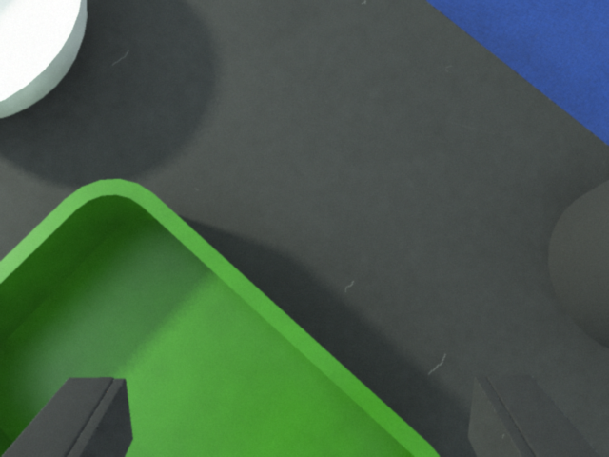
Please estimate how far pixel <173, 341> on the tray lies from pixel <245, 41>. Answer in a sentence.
The distance is about 0.156 metres.
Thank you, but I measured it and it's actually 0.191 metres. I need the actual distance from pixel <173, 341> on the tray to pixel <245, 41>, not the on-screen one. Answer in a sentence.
That's given as 0.191 metres.
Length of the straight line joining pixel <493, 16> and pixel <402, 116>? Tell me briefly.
1.527 metres
